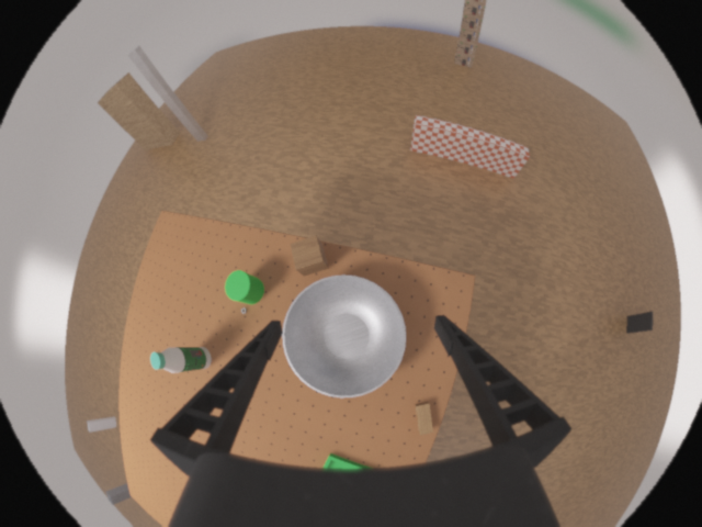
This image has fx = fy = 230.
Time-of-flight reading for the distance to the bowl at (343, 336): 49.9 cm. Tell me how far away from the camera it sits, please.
49.9 cm, as you mentioned.
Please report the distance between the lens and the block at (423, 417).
It's 41.5 cm away.
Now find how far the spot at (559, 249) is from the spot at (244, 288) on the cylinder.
It comes to 253 cm.
